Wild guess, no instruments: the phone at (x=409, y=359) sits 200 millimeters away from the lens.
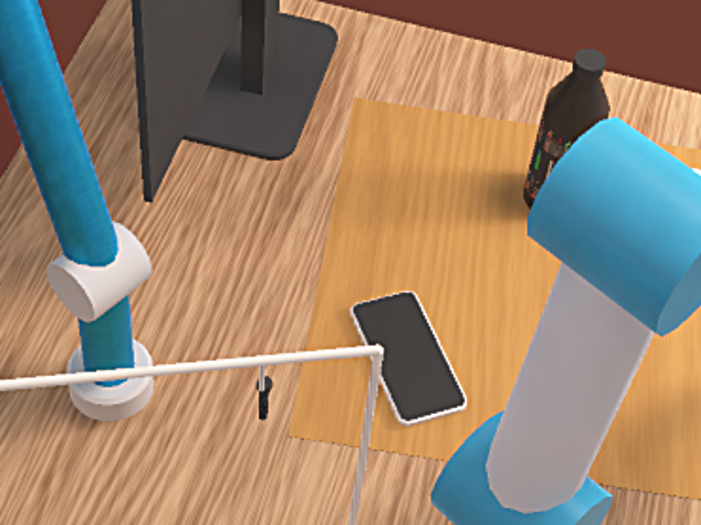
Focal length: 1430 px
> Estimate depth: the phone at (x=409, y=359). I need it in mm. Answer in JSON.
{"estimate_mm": 1349}
